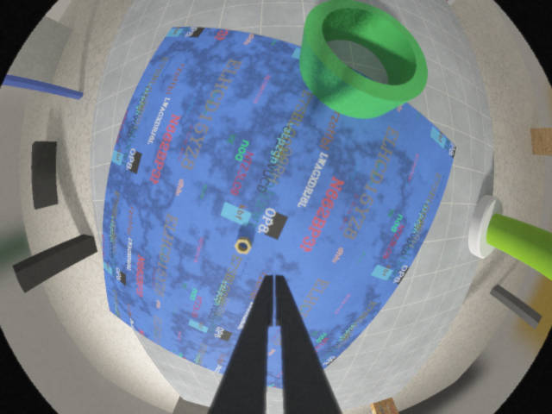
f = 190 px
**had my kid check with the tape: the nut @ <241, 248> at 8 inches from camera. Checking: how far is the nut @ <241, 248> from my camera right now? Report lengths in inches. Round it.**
8

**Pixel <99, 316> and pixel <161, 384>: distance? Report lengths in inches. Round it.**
60

